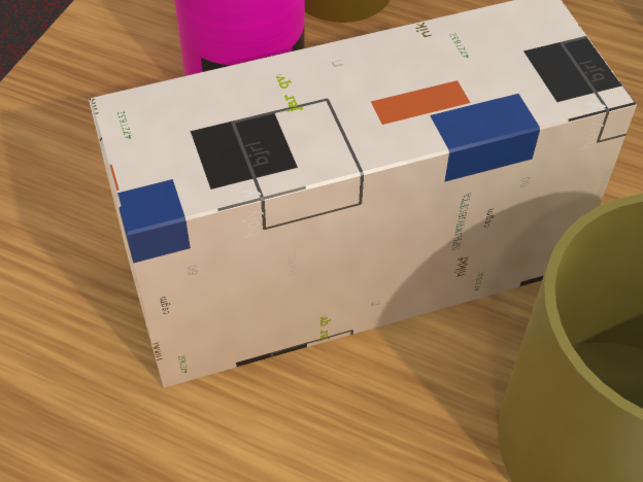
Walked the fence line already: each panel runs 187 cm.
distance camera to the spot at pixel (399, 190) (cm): 32
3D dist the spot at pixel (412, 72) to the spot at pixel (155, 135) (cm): 9
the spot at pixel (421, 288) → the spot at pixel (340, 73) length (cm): 9
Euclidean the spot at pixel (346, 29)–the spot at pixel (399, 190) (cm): 18
